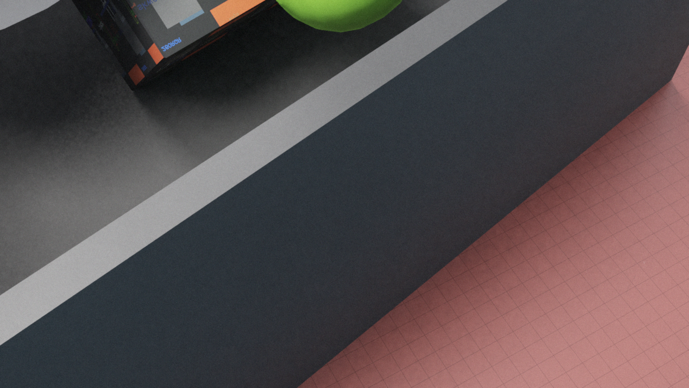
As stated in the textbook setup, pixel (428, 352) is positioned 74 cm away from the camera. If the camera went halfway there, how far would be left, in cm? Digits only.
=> 37
